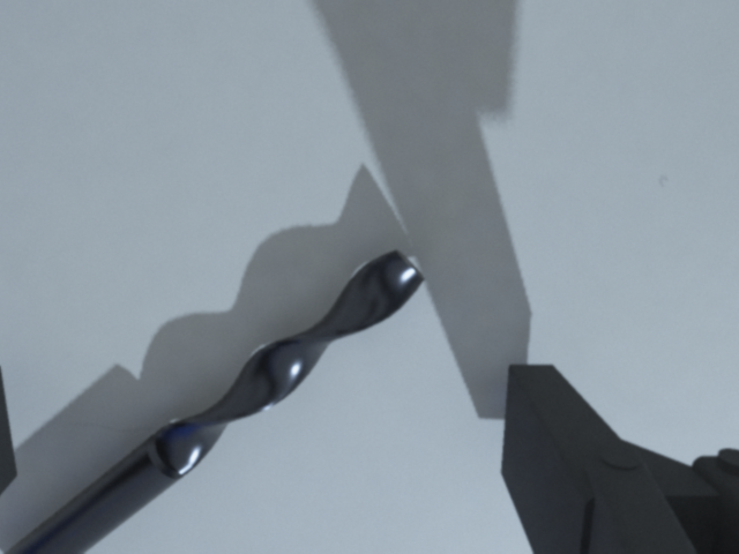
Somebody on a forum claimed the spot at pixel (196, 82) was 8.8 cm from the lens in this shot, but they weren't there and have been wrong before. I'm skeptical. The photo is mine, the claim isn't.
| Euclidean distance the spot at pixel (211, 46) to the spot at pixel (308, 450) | 7.8 cm |
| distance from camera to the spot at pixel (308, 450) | 13.2 cm |
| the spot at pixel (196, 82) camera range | 11.3 cm |
